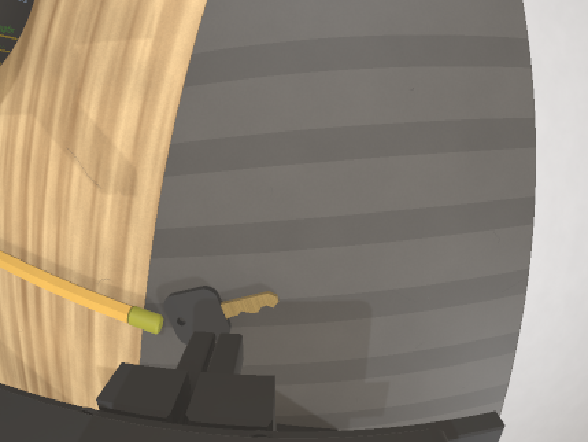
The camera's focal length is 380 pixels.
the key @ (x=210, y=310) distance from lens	147 mm
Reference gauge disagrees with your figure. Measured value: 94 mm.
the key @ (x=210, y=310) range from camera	94 mm
